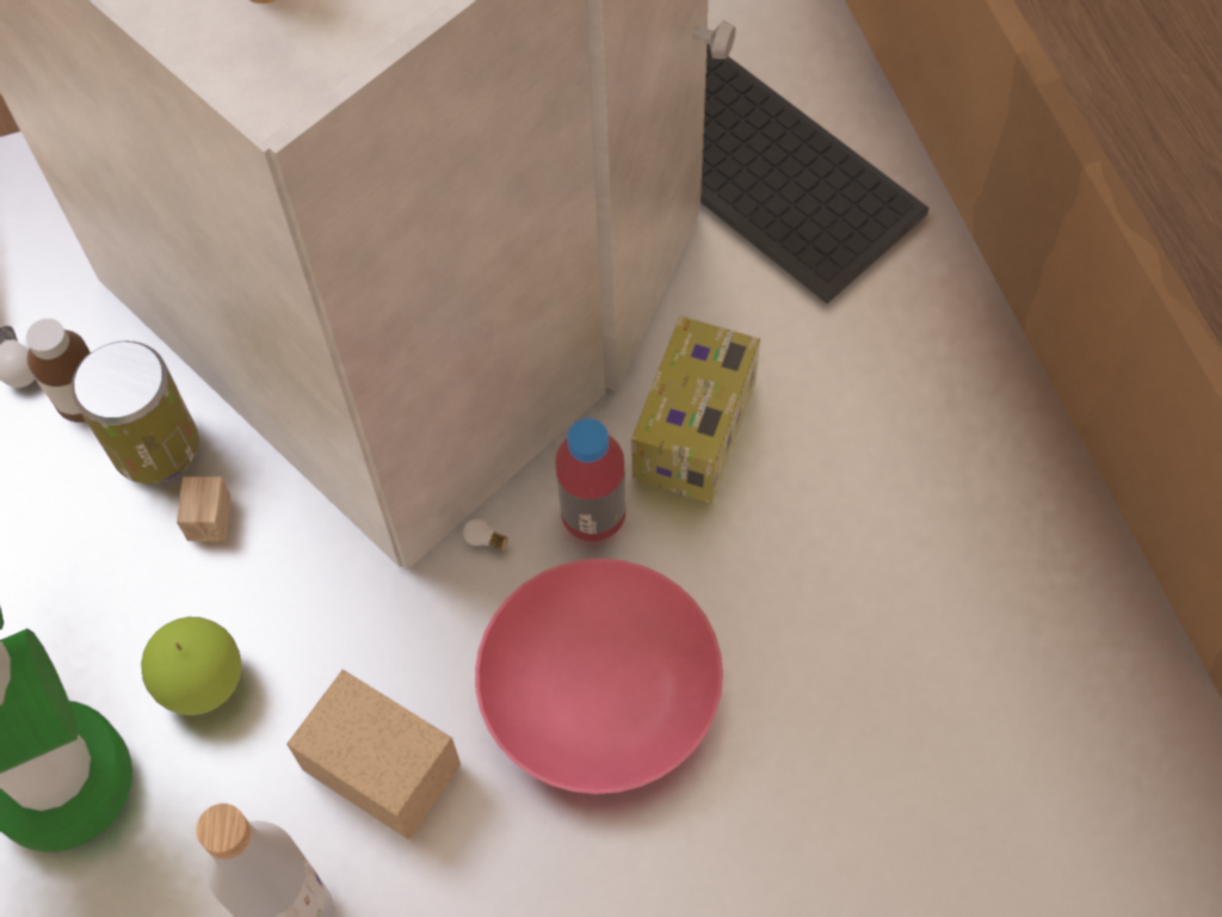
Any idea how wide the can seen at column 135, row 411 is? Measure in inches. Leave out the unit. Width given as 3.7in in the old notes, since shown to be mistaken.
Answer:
2.8
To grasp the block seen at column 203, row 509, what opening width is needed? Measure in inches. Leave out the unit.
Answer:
1.5
